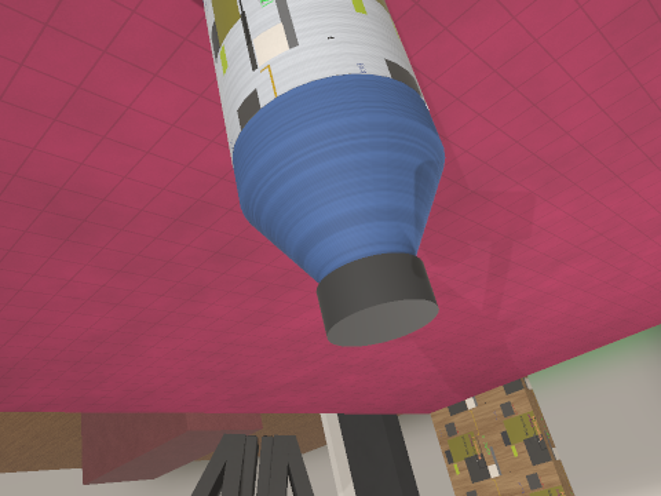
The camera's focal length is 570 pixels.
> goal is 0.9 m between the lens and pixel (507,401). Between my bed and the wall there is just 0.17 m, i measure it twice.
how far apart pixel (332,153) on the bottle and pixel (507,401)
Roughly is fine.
1.95 m.
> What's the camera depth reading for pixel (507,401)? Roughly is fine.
1.93 m.
